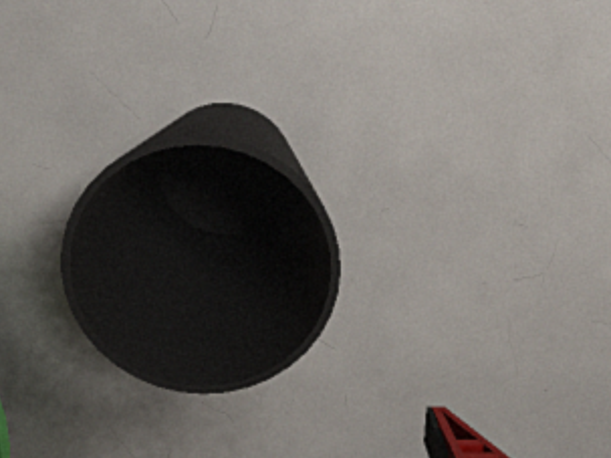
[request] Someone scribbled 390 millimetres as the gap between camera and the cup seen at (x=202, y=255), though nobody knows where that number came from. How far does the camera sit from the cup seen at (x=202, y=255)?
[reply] 344 millimetres.
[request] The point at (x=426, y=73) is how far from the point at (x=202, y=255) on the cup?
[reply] 123 millimetres.
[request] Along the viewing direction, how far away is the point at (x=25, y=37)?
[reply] 333 millimetres.
